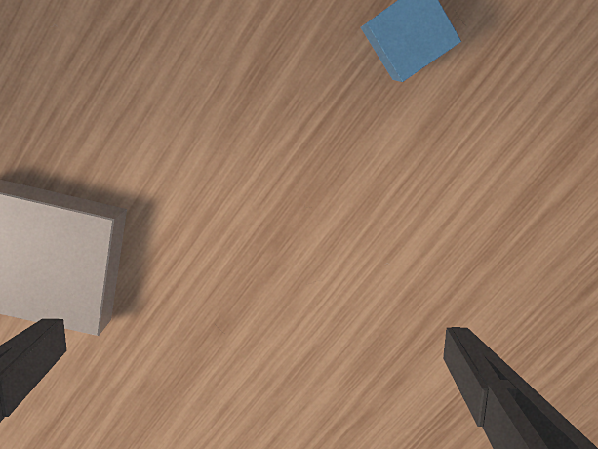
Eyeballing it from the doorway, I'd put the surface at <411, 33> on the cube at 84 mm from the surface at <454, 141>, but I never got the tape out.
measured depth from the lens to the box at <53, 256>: 276 mm
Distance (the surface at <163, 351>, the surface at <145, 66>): 169 mm
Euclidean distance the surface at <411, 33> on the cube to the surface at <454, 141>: 69 mm
